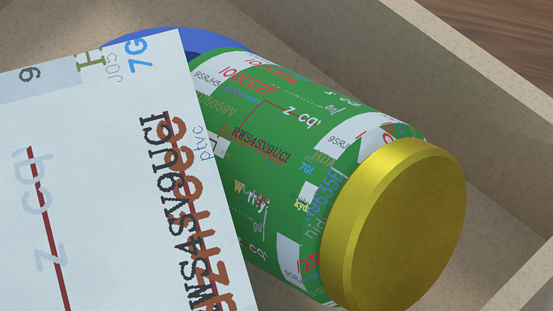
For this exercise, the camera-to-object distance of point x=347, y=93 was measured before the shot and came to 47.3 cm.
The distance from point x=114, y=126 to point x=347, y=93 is 12.7 cm.
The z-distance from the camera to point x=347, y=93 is 47.3 cm.
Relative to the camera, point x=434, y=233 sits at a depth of 37.2 cm.
